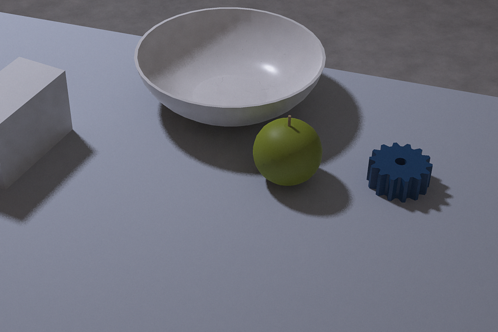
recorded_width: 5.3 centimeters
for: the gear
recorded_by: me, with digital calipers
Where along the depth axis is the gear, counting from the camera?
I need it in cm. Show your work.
Real span = 5.3 cm (your figure)
Edges: (368, 168), (430, 176)
Span in the image = √((430 − 368)² + (176 − 168)²) = 63 px
Focal length ≈ 910 px
Depth = focal length × real span ÷ span in the image = 910 × 5.3 ÷ 63 = 76.6 cm
